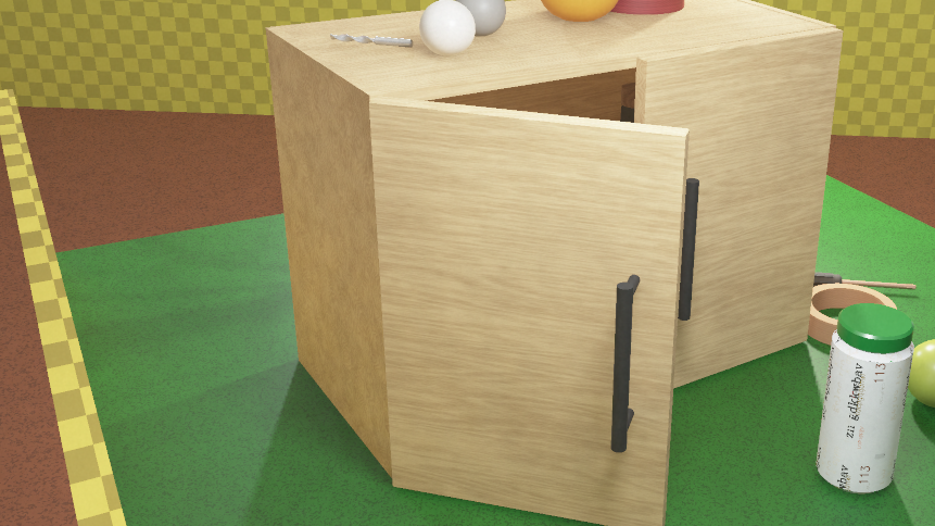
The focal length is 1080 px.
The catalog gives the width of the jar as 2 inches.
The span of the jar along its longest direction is 5 inches.
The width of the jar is 2 inches.
